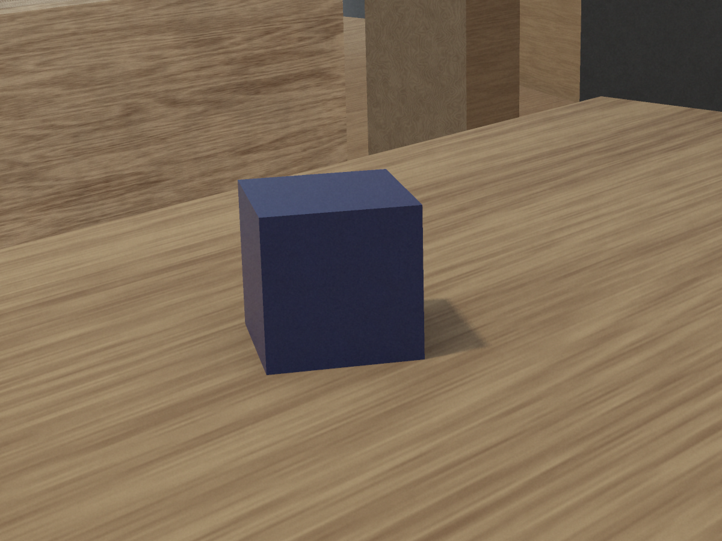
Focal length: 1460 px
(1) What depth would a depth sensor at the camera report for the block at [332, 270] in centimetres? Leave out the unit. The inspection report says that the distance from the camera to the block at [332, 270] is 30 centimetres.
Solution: 30
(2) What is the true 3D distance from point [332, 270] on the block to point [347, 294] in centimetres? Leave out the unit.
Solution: 0.6
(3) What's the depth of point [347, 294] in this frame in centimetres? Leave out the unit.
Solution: 30.2
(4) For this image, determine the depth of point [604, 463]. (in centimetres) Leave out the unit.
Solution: 25.8
